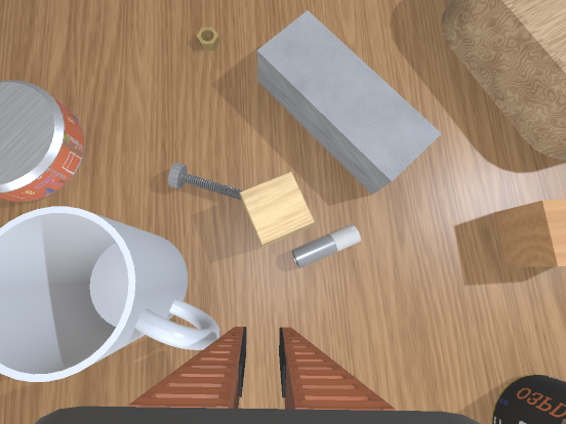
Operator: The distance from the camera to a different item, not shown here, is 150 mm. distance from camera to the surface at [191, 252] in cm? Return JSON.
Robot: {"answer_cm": 23.6}
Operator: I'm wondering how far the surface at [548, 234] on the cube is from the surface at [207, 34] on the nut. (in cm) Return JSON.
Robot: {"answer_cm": 29.4}
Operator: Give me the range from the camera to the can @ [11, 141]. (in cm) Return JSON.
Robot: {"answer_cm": 20.6}
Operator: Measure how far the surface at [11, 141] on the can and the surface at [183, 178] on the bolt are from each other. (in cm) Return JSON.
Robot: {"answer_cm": 11.6}
